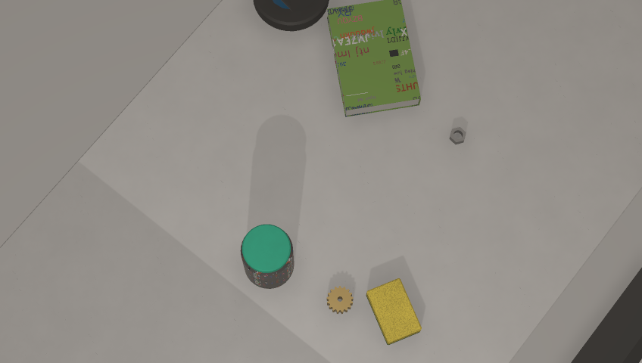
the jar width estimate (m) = 0.08
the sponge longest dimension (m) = 0.1
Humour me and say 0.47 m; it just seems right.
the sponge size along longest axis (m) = 0.1
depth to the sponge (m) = 2.07
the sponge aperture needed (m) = 0.06
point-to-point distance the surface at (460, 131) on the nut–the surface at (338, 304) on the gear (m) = 0.38
